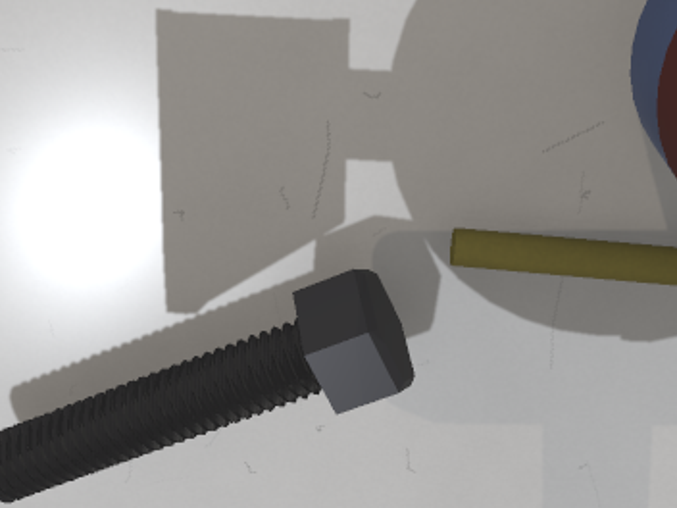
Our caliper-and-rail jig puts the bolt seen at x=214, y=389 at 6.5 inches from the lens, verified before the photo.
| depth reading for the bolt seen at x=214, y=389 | 6.5 inches. |
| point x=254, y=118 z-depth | 6.3 inches. |
